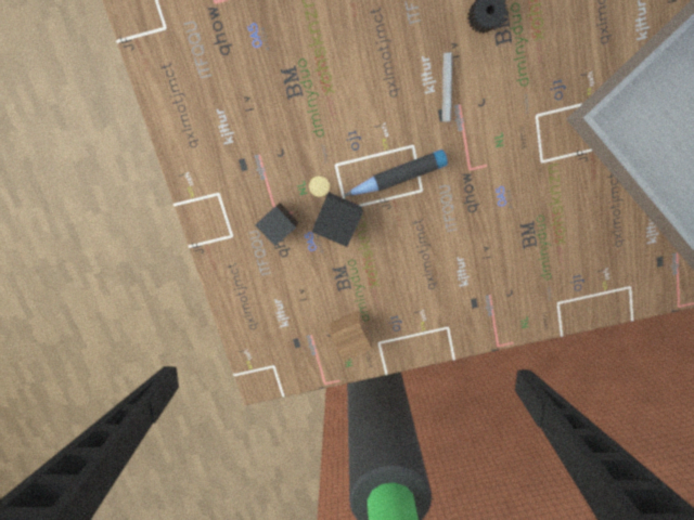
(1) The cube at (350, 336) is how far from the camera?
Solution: 15.8 in
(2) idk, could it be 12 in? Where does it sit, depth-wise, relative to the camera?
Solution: 15.8 in
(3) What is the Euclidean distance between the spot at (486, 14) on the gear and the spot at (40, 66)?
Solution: 40.7 in
